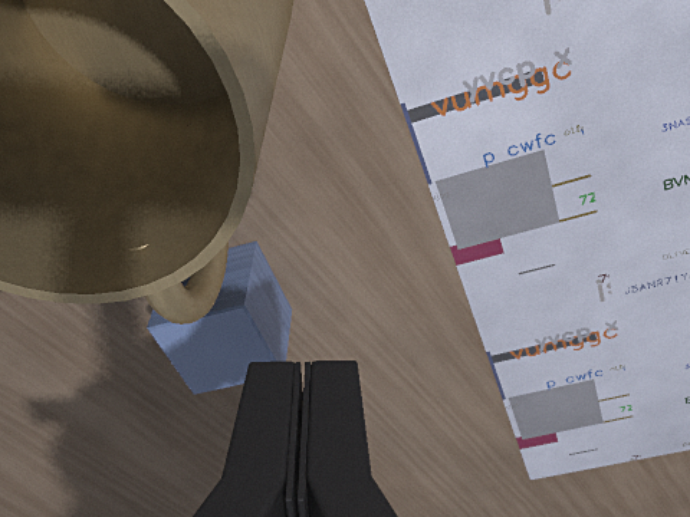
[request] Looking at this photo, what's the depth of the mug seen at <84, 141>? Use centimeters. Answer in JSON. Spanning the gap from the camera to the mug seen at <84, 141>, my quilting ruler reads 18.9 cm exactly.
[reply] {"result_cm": 18.9}
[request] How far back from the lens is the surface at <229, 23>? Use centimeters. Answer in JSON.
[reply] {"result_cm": 12}
